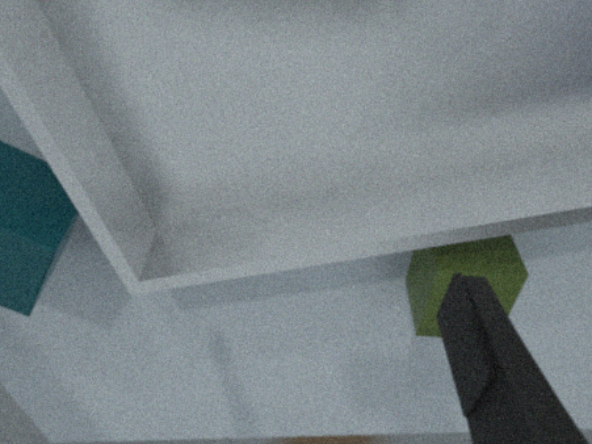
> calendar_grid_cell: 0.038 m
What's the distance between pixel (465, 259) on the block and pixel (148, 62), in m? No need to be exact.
Roughly 0.14 m in a straight line.
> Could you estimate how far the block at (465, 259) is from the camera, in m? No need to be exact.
The camera is 0.22 m from the block at (465, 259).
